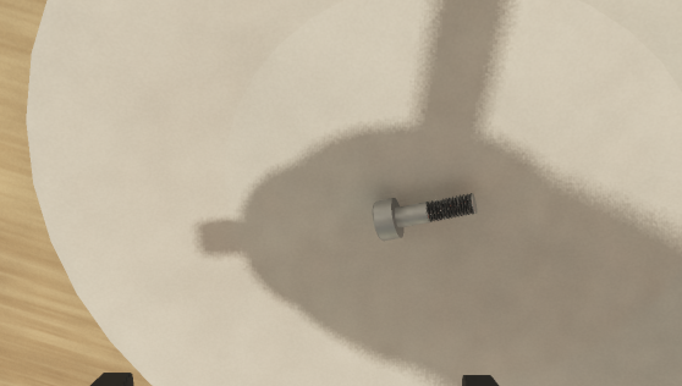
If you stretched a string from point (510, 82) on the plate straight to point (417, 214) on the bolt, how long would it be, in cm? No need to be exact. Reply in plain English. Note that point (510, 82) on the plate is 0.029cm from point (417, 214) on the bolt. That 0.029cm doesn't fit this picture. I'd estimate 4cm.
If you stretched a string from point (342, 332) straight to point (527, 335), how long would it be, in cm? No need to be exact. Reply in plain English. The distance is about 6cm.
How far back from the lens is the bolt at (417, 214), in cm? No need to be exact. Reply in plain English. 19cm from the camera.
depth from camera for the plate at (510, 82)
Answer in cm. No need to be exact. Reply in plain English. Somewhere near 17cm.
